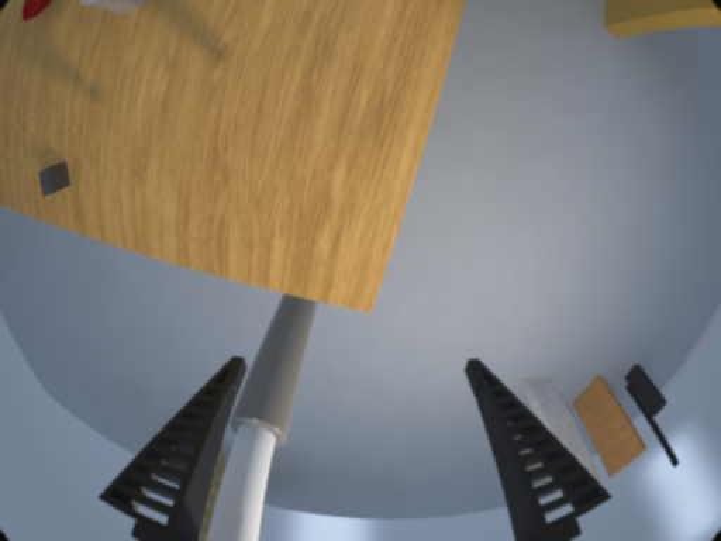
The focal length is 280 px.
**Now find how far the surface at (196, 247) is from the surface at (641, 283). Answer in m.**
1.972m

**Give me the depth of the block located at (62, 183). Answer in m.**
0.175m

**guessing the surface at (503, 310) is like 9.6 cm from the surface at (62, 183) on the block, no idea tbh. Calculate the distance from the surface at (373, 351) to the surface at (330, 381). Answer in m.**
0.298m

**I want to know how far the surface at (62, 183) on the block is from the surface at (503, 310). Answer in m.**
1.357m

